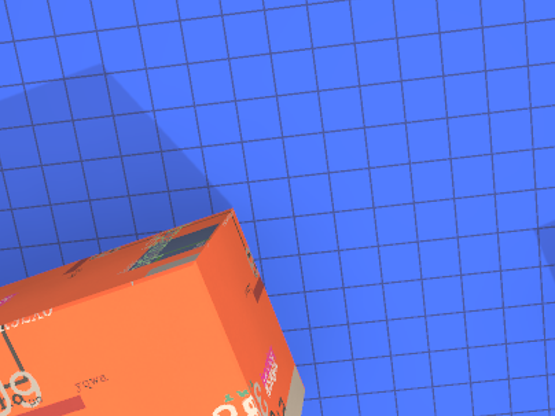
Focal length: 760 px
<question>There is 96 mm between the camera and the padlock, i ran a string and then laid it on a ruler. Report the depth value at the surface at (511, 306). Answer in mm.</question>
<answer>226 mm</answer>
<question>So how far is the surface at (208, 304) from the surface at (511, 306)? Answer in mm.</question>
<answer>100 mm</answer>
